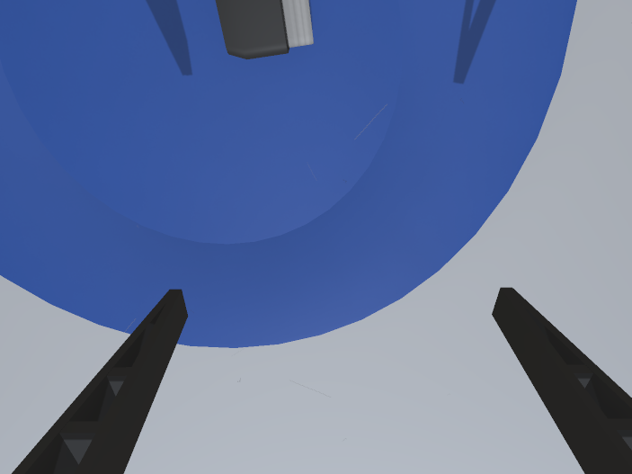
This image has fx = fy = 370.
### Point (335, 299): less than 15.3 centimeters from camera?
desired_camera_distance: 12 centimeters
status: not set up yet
no

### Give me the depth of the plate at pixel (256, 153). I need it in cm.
15.5 centimeters

